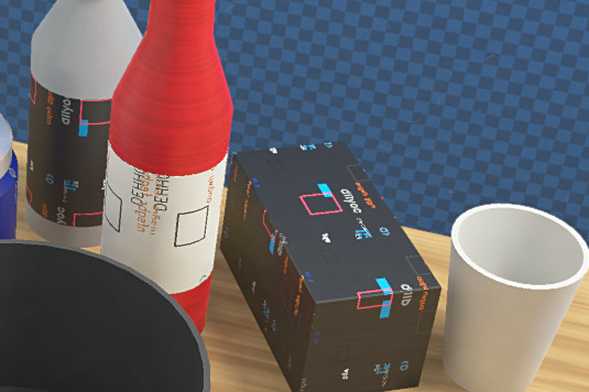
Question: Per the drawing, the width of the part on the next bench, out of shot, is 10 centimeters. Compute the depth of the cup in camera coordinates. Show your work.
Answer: Real size ≈ 5.9 cm
Edges: (449, 273), (558, 326)
Size in pixels = √((558 - 449)² + (326 - 273)²) = 121 px
Focal length ≈ 1550 px
Depth = focal length × real size / size in pixels = 1550 × 5.9 / 121 = 75.6 cm
